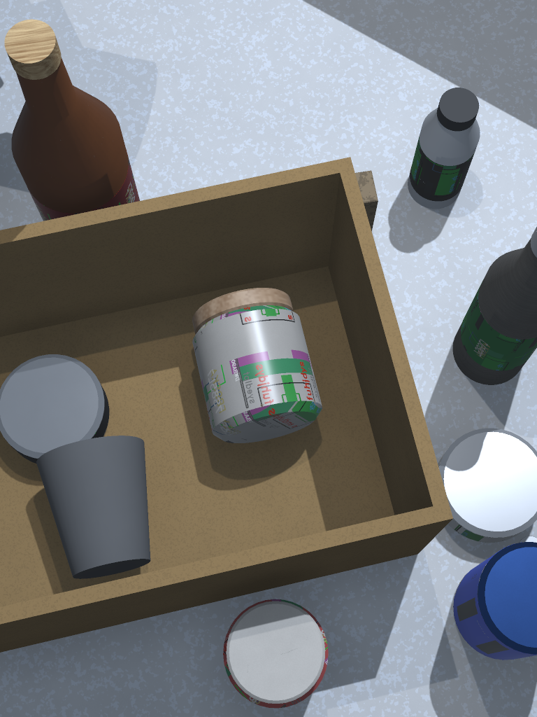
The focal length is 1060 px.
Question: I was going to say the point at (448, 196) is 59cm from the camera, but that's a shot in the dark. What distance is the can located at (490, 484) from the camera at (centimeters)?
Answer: Close to 80.8cm.

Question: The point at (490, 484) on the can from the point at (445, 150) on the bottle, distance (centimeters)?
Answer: The distance is about 26.1cm.

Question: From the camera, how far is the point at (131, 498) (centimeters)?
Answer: Around 77.3cm.

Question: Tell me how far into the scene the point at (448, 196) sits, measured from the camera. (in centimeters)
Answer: Depth: 89.7cm.

